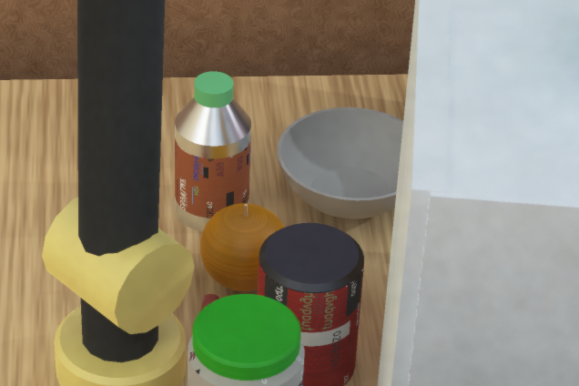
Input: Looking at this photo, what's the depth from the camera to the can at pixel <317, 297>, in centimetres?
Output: 129 centimeters
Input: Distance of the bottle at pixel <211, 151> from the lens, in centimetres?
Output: 144.7 centimeters
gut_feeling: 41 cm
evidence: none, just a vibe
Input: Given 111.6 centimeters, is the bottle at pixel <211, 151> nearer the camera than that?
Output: No
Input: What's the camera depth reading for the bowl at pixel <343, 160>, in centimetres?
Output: 156.5 centimeters
